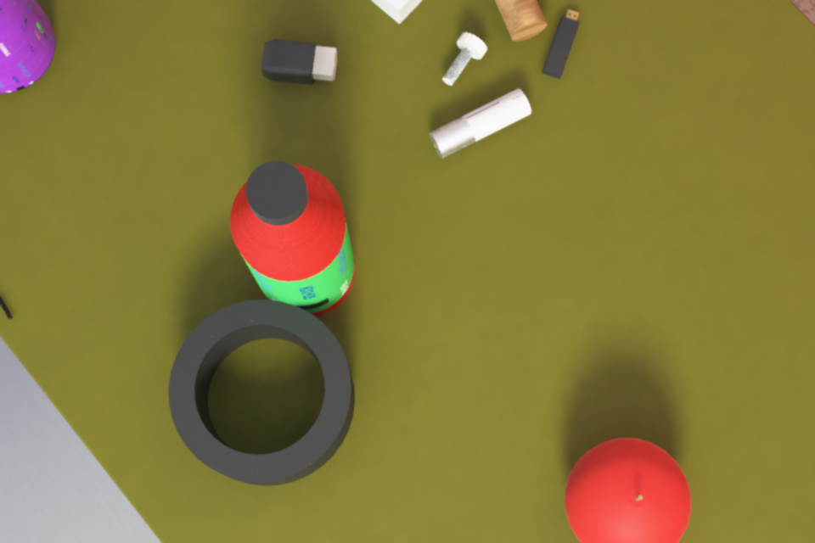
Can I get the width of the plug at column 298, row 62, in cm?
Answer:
2.6
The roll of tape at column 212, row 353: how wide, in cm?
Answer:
11
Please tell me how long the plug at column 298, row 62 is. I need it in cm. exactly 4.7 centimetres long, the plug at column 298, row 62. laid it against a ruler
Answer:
4.7
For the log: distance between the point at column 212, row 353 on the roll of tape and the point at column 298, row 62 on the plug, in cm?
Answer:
19.8
